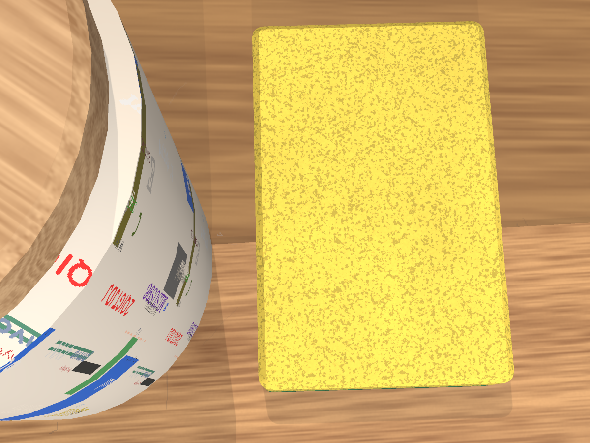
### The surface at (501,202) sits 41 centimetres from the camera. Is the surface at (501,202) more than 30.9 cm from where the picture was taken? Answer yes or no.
Yes.

